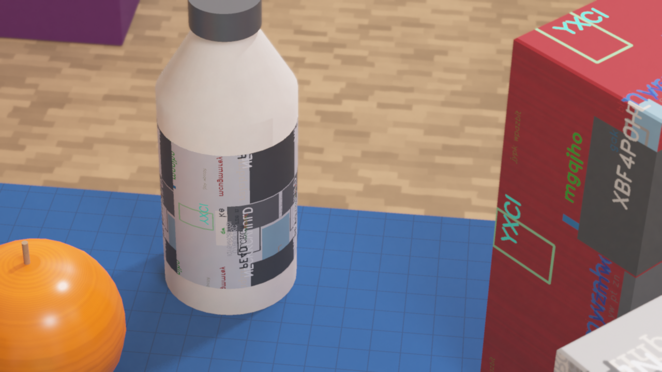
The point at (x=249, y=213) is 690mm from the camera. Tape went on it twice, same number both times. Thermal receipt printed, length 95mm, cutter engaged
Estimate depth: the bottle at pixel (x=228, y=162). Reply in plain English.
It's 672mm away.
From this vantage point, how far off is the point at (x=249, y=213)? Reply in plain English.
Based on your figure, 690mm.
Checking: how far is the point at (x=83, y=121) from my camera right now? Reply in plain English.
The camera is 2003mm from the point at (x=83, y=121).
